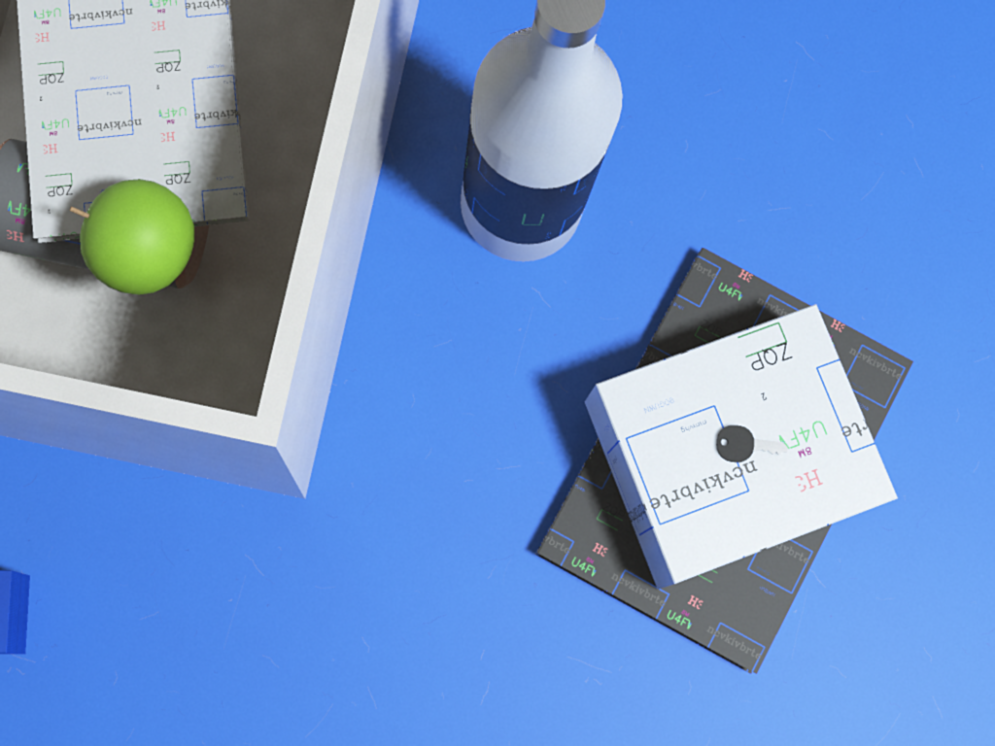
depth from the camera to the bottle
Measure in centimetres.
77.8 cm
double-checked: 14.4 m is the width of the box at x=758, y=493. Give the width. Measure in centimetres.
14.4 m can't be right. It looks like about 14.4 cm.
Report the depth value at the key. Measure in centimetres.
88.6 cm
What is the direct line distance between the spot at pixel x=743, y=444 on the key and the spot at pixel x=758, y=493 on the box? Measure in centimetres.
2.9 cm
